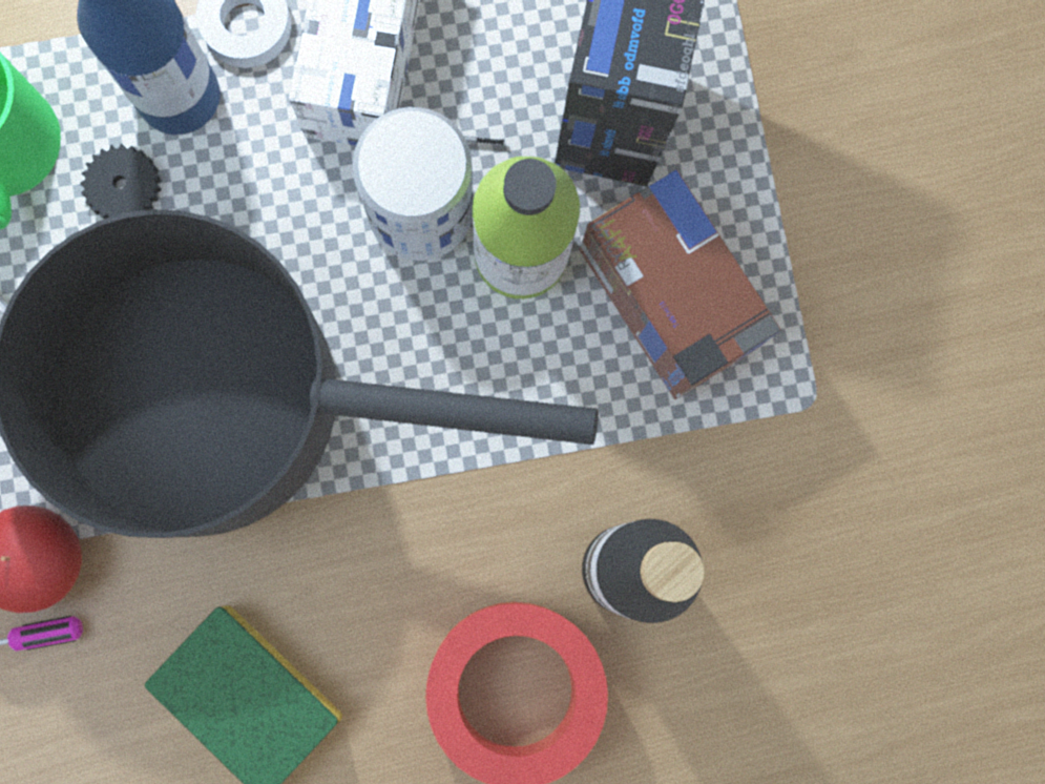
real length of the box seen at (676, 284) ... 12.4 centimetres
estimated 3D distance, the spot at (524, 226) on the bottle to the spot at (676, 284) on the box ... 12.2 centimetres
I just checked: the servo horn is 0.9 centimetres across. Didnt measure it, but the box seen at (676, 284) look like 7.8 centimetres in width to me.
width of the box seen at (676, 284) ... 8.4 centimetres
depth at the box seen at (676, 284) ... 85.2 centimetres
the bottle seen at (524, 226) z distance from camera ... 78.6 centimetres
